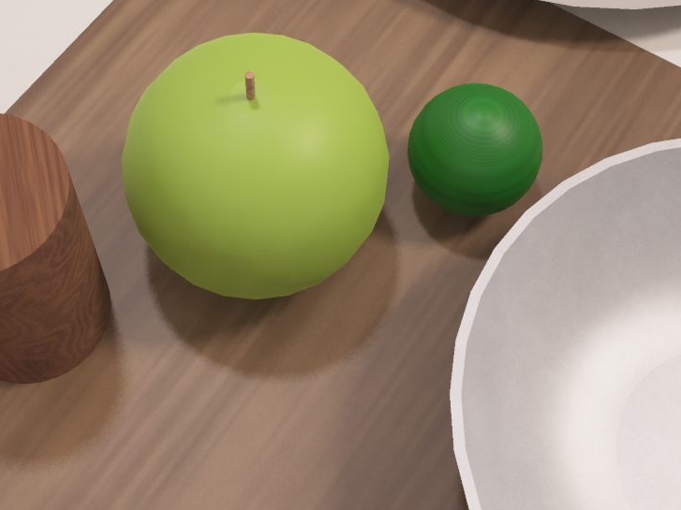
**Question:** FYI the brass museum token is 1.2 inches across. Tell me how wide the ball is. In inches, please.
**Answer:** 1.6 inches

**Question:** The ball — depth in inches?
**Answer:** 13.6 inches

